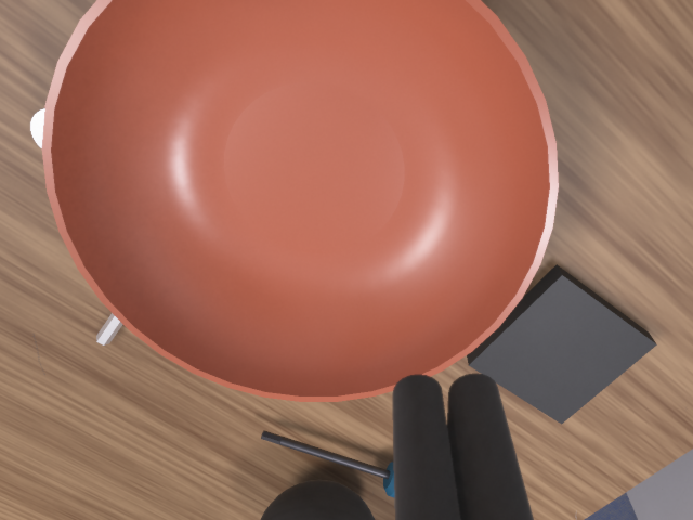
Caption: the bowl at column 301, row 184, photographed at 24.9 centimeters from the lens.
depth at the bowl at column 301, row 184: 24.9 centimeters
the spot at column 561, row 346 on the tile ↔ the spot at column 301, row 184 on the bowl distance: 14.2 centimeters
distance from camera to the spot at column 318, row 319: 26.9 centimeters
